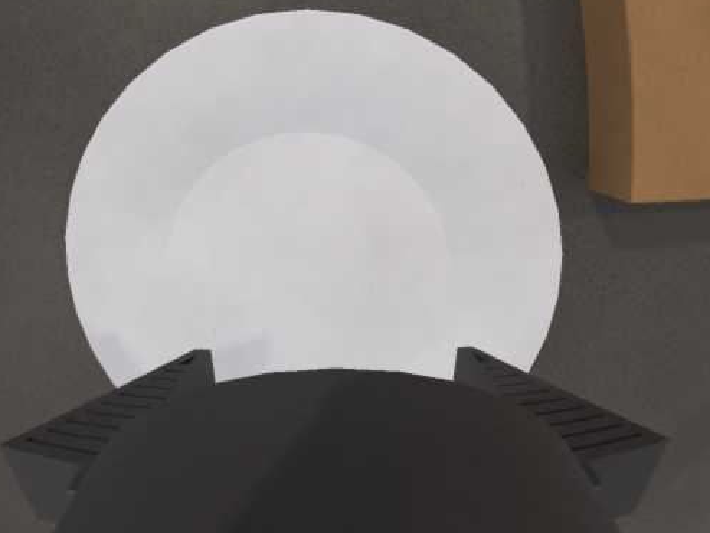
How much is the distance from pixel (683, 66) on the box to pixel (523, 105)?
0.076 m.
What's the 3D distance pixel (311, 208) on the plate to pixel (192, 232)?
0.056 m.
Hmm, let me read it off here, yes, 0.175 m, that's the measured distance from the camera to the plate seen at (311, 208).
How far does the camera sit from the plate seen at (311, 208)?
0.175 m.
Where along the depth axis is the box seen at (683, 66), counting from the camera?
0.128 m.
